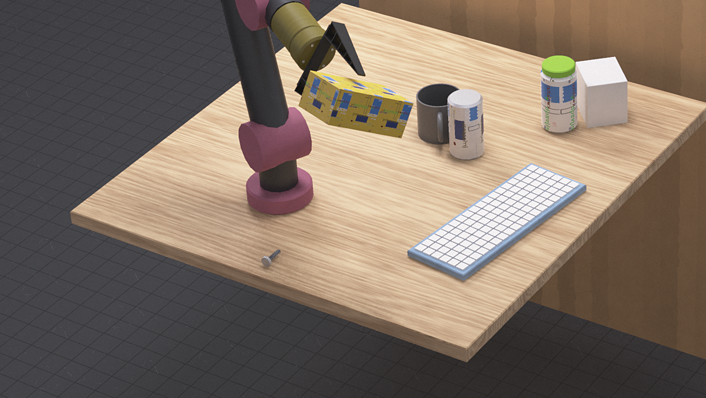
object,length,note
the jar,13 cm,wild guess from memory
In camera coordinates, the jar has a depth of 455 cm.
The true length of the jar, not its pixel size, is 15 cm.
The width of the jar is 7 cm.
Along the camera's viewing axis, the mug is 456 cm out.
